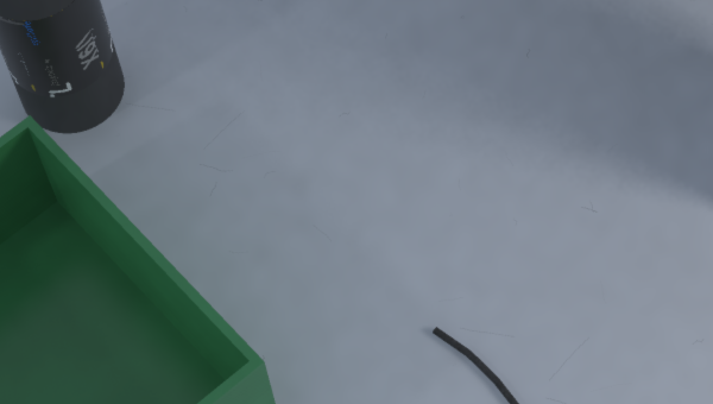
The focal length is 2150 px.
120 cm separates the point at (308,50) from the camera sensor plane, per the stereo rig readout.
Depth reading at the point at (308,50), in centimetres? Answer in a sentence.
The camera is separated from the point at (308,50) by 120 cm.
